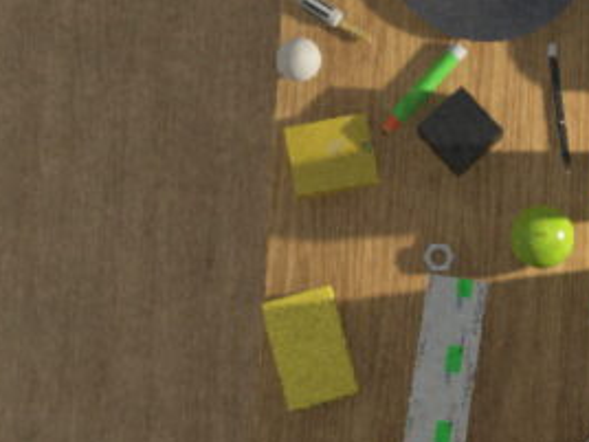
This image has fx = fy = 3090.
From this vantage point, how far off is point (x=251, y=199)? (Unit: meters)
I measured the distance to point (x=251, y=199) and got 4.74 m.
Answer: 4.74 m
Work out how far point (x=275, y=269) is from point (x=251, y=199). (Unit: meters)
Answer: ~1.01 m
